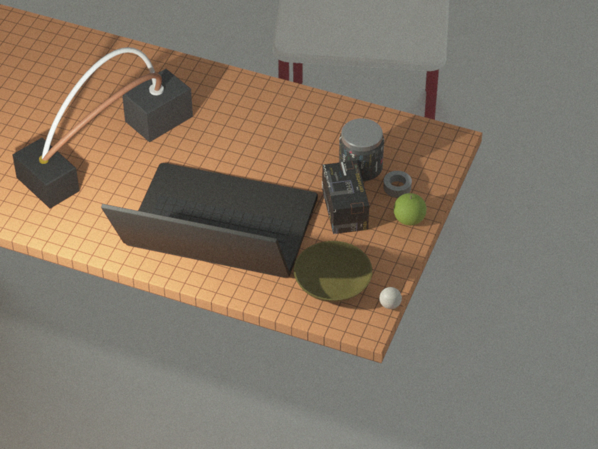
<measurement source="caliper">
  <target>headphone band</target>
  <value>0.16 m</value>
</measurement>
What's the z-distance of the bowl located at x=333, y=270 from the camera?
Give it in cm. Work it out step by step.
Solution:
Real span ≈ 14.3 cm
Edges: (294, 271), (372, 271)
Span in pixels = 372 - 294 = 78 px
Focal length ≈ 1680 px
Distance from the camera = focal length · real span / span in pixels = 1680 · 14.3 / 78 = 308.0 cm
